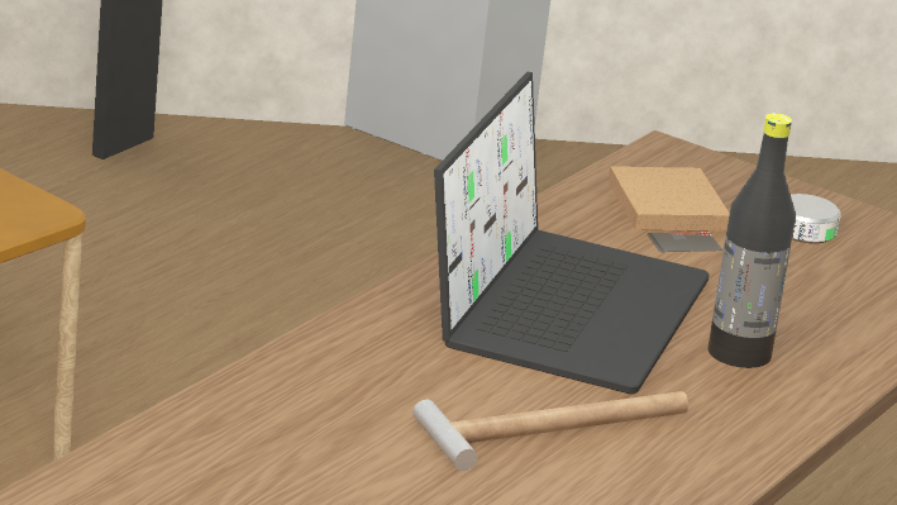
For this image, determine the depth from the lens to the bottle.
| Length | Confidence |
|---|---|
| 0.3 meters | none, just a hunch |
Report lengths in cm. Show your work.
True size ~ 30.8 cm
Edge pixels: (737, 366), (779, 114)
Size in pixels = sqrt((779 - 737)**2 + (366 - 114)**2) = 255 px
Focal length ~ 2730 px
Distance from the camera = focal length * true size / size in pixels = 2730 * 30.8 / 255 = 329.7 cm
